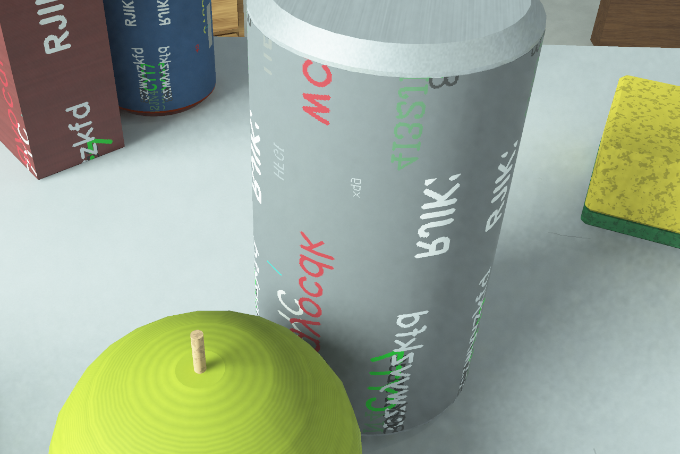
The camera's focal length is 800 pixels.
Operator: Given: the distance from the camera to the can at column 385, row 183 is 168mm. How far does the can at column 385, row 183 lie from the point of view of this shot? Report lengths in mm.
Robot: The depth is 168mm.
